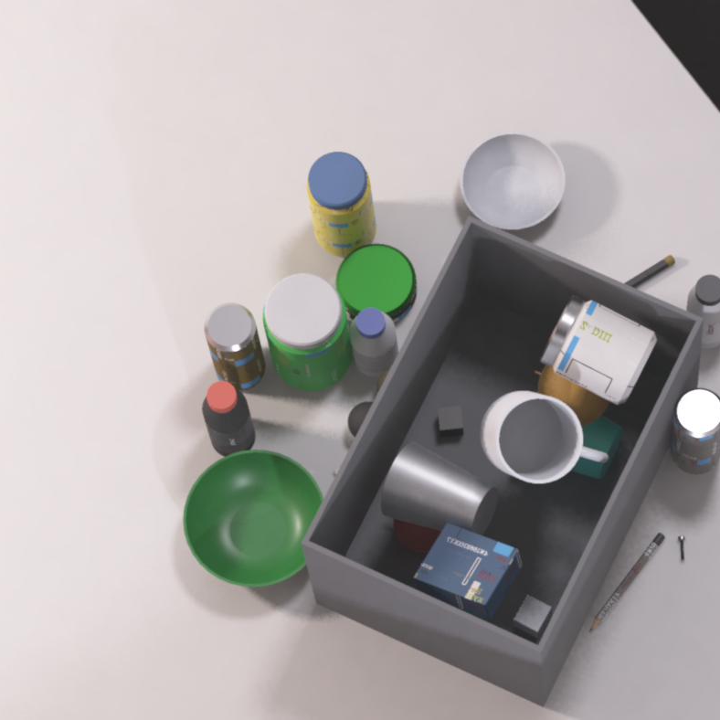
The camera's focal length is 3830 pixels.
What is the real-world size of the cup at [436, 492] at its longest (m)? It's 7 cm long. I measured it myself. 0.07
